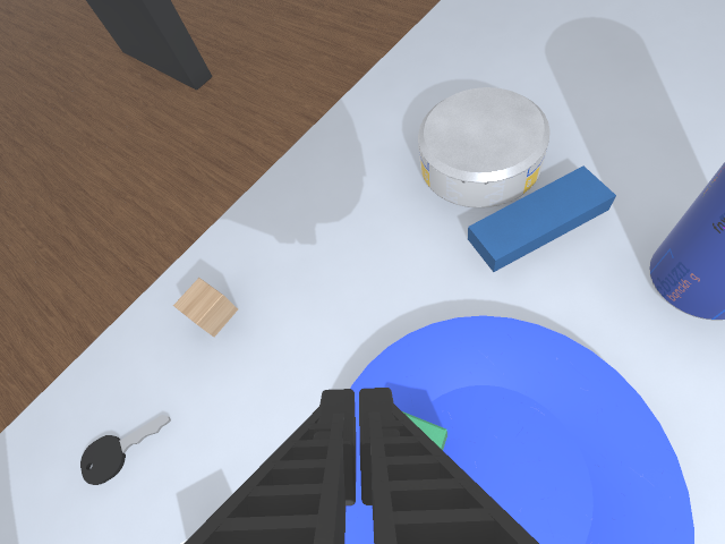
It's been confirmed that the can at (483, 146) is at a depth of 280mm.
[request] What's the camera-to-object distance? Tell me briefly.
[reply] The depth is 280mm.
